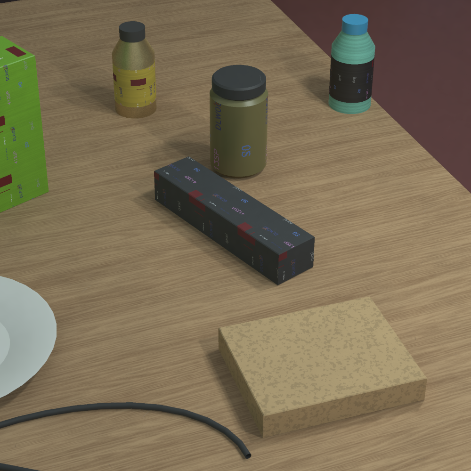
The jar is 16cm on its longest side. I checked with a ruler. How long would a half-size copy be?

8cm.

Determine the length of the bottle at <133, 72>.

15cm.

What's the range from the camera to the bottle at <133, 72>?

182.4cm.

